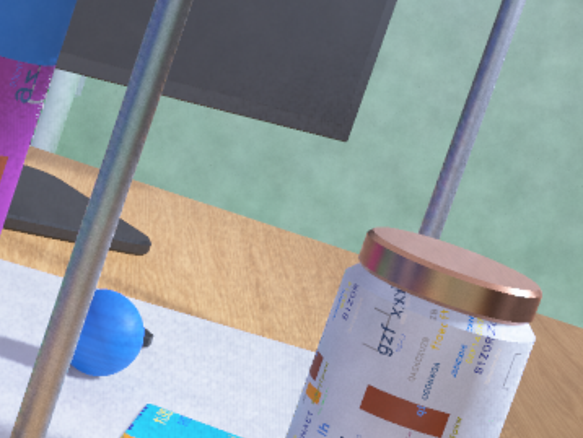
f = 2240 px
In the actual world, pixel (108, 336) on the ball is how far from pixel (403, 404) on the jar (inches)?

about 7.7 in

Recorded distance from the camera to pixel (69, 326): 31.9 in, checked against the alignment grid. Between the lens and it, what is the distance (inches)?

31.9 in

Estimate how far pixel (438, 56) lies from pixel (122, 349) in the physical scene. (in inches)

about 117.5 in

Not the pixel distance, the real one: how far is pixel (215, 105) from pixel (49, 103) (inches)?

about 35 in

